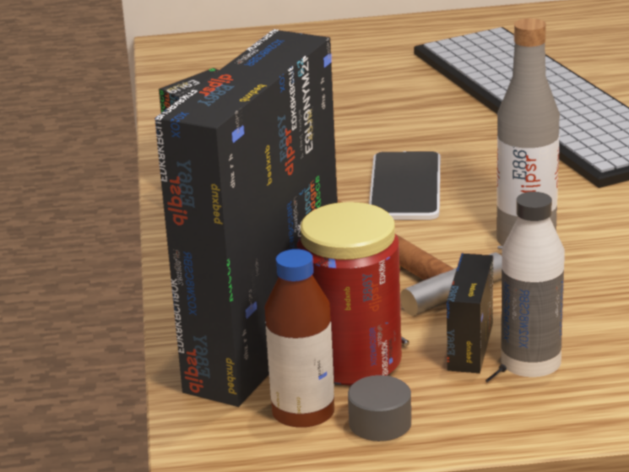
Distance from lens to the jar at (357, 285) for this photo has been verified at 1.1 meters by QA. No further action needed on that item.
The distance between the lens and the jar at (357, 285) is 1.1 meters.
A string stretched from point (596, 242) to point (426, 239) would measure 0.13 meters.
